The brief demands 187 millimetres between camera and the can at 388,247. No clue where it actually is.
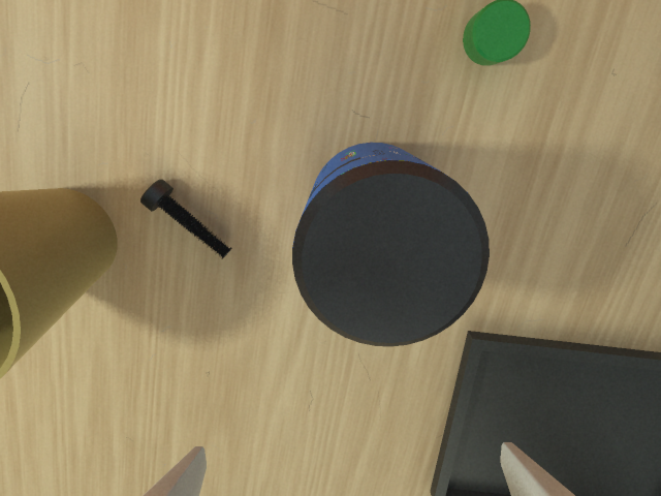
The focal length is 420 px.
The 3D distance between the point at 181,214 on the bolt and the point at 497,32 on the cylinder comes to 198 millimetres.
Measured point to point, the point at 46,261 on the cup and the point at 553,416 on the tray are 328 millimetres apart.
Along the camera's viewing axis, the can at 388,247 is 153 millimetres out.
